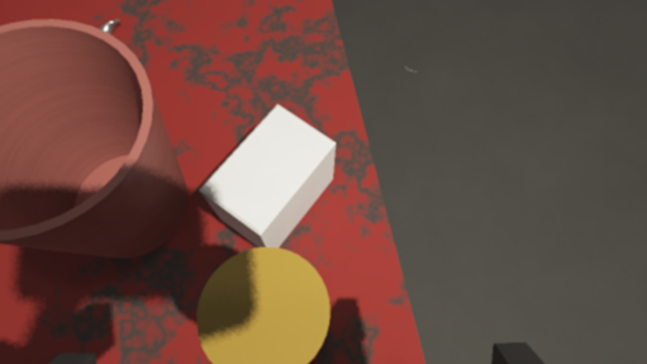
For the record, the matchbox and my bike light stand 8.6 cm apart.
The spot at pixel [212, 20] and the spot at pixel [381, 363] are 21.3 cm apart.
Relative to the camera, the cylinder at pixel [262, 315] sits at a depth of 10.9 cm.
